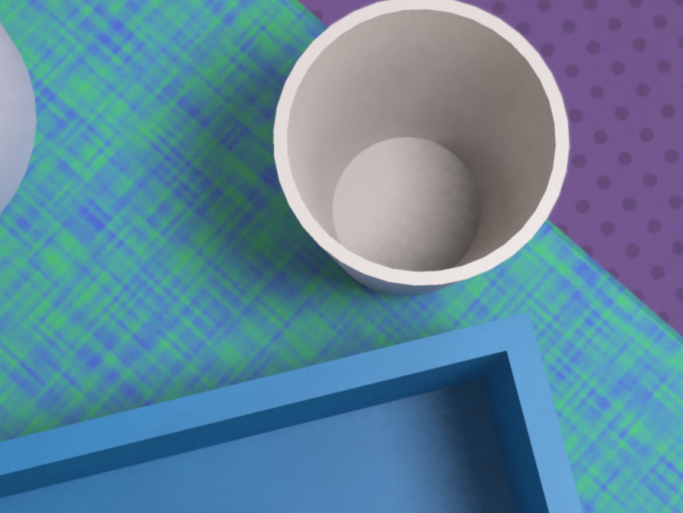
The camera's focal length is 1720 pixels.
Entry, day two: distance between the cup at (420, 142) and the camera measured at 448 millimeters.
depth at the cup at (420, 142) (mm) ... 448
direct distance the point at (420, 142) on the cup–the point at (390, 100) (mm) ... 29
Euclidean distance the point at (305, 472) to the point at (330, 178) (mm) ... 74
